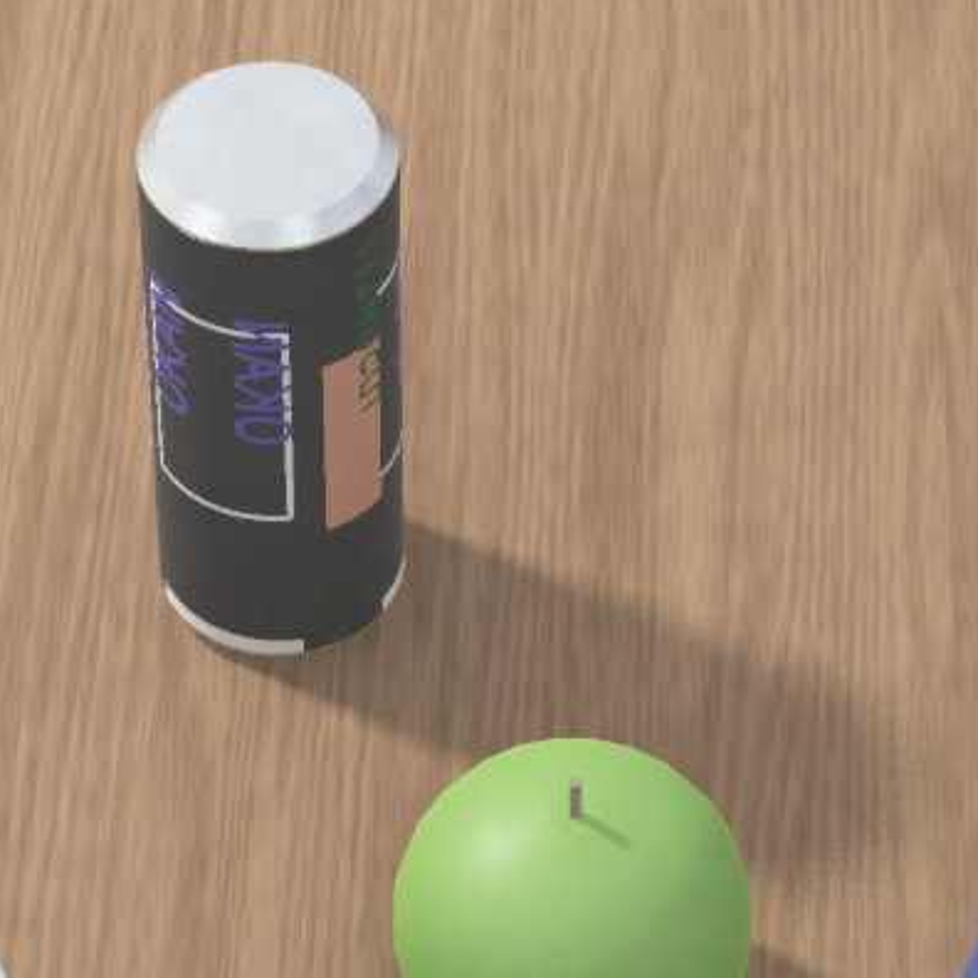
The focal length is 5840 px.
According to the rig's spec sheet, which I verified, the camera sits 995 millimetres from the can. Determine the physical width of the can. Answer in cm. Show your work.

Distance from the camera ≈ 99.5 cm (given)
Endpoints: (149, 361), (401, 357)
Size in pixels = √((401 − 149)² + (361 − 357)²) = 252 px
Real size = distance from the camera × size in pixels / focal length = 99.5 × 252 / 5840 = 4.3 cm
